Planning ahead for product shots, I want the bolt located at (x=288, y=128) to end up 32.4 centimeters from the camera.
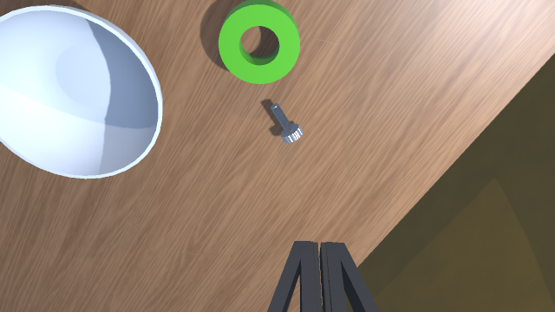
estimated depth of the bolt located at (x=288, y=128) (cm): 41.5
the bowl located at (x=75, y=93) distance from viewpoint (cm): 40.7
